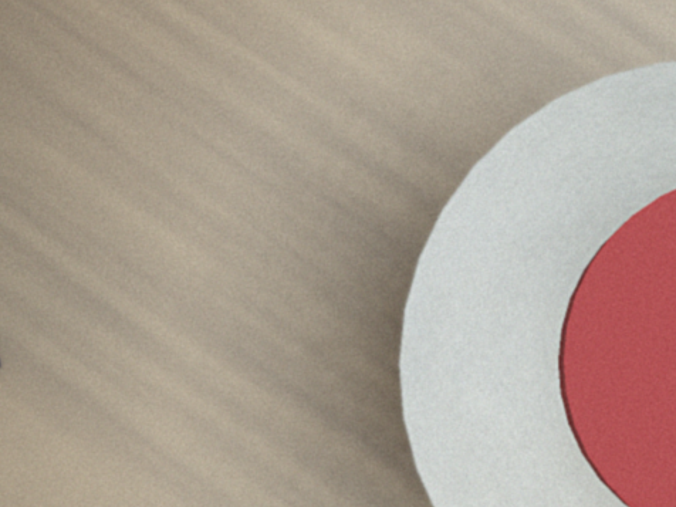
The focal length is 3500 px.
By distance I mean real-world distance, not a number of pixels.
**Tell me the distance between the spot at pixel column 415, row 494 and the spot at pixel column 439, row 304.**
113 millimeters

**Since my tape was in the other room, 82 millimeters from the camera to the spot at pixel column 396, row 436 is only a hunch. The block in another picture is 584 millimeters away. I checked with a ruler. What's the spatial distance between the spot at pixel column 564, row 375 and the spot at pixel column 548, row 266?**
26 millimeters

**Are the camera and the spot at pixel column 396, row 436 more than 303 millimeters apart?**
yes

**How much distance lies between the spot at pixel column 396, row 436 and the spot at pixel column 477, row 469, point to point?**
116 millimeters

